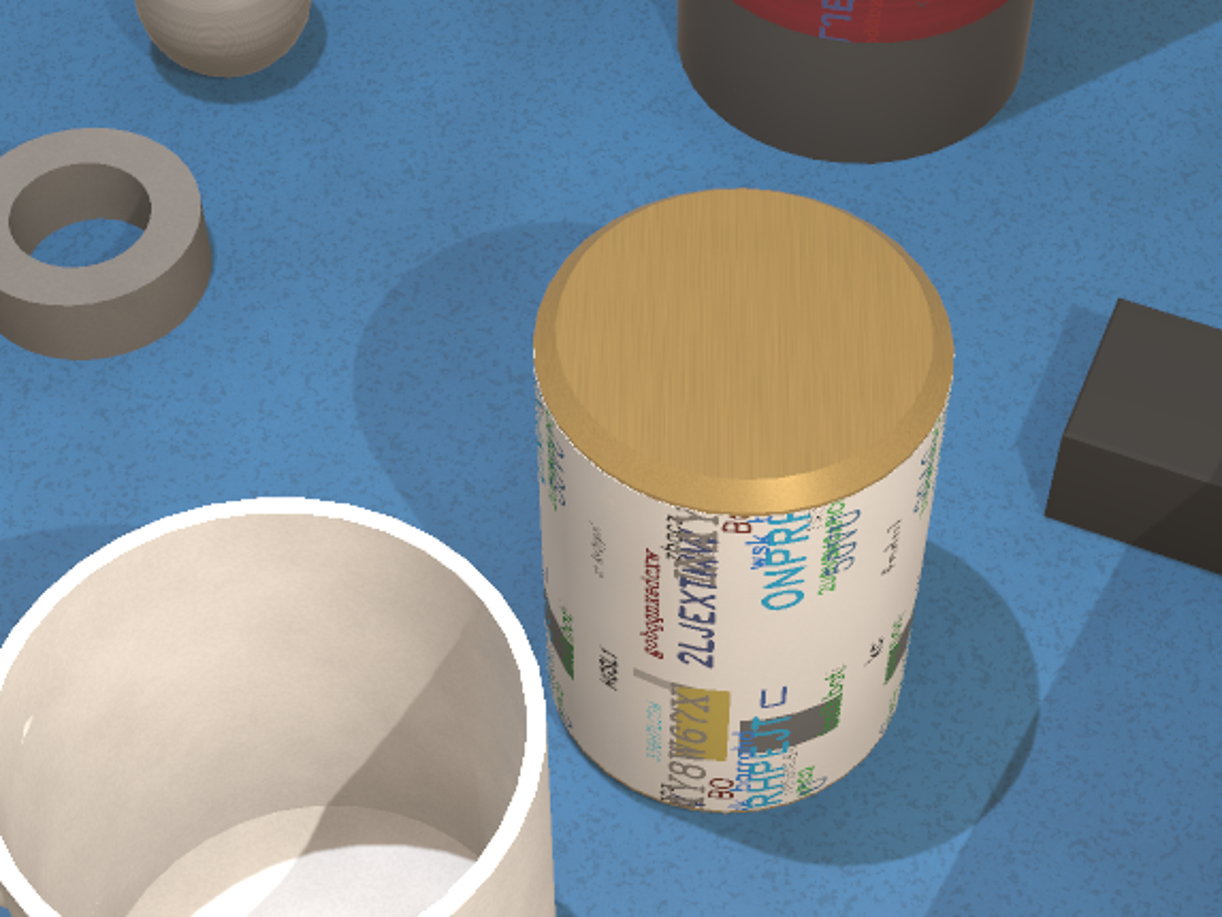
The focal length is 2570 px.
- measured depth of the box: 535 millimeters.
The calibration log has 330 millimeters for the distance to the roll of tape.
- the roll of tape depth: 330 millimeters.
